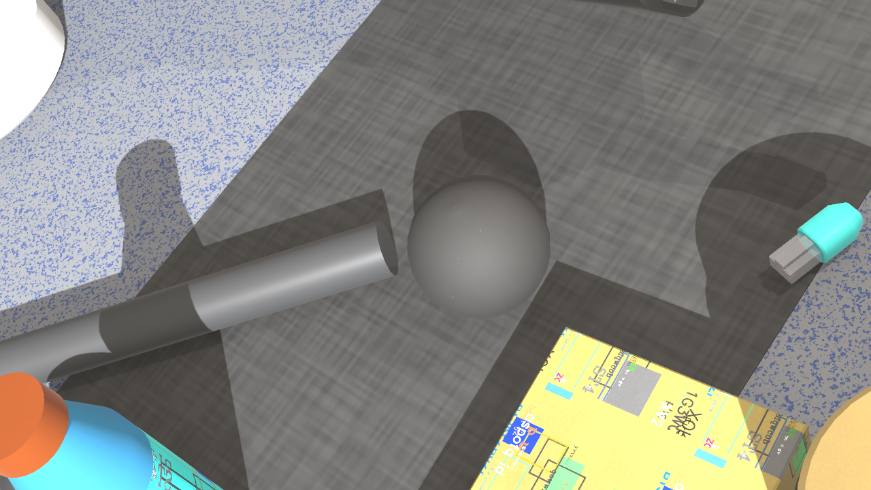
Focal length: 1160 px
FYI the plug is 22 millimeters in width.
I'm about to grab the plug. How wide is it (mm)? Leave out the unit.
22
